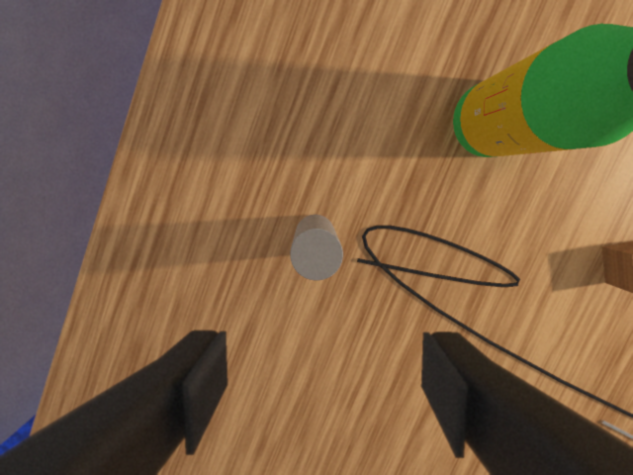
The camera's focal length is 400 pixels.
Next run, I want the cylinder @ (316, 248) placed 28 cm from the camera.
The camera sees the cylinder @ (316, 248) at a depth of 22.4 cm.
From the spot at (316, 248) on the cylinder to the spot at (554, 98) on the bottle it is 13.4 cm.
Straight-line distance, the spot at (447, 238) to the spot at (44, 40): 46.3 cm.
